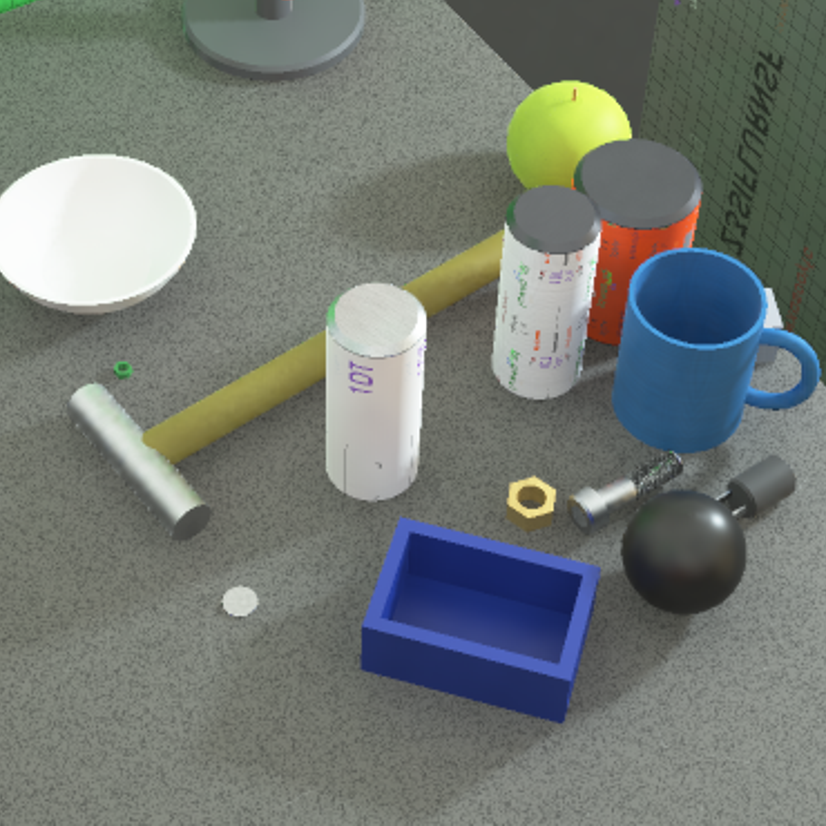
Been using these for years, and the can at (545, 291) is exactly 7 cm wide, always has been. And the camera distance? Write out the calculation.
Actual size = 7.0 cm (given)
Endpoints: (500, 286), (591, 299)
Apparent size = √((591 − 500)² + (299 − 286)²) = 92 px
Focal length ≈ 2120 px
Depth = focal length × actual size ÷ apparent size = 2120 × 7.0 ÷ 92 = 161.3 cm
